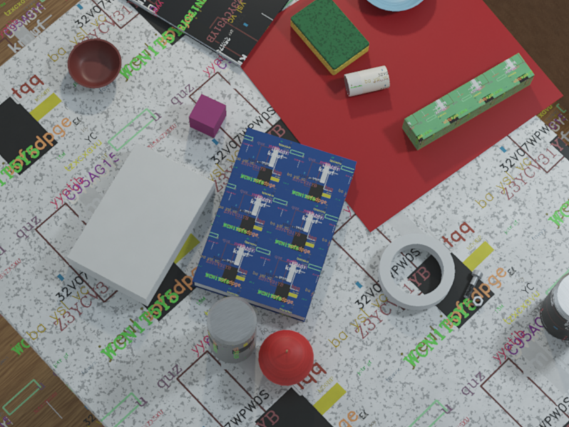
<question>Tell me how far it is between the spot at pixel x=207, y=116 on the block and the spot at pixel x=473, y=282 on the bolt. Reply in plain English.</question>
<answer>Close to 0.45 metres.</answer>
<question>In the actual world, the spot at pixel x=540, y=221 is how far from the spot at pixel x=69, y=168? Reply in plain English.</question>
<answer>About 0.69 metres.</answer>
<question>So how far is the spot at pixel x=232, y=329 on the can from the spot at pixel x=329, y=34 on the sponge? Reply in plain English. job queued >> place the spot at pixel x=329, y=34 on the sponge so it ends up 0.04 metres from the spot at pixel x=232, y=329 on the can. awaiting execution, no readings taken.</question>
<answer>Approximately 0.5 metres.</answer>
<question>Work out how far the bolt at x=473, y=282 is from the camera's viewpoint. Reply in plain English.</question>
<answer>It's 2.08 metres away.</answer>
